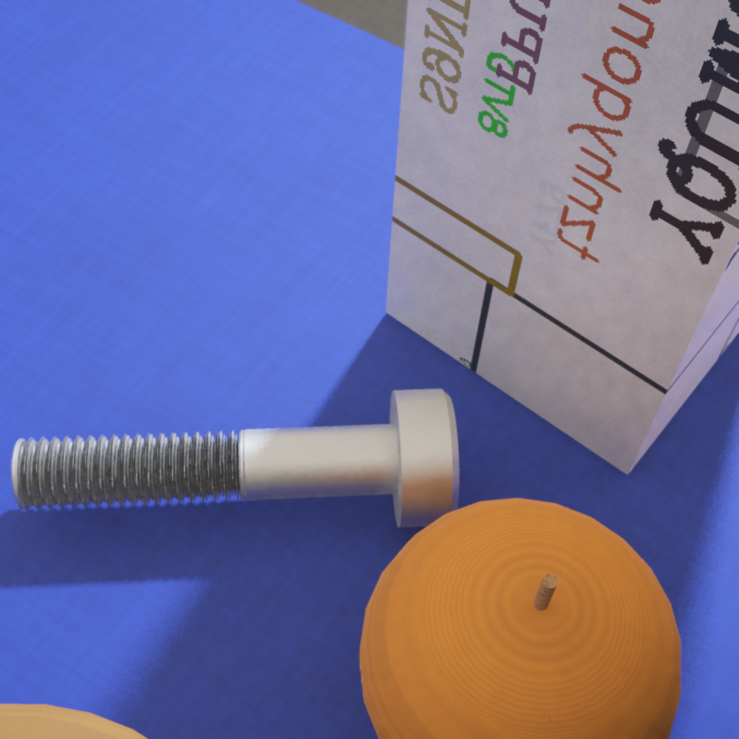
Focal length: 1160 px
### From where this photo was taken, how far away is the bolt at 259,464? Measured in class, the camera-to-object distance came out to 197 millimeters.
197 millimeters

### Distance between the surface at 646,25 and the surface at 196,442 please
~101 millimeters

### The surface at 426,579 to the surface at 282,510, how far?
~54 millimeters

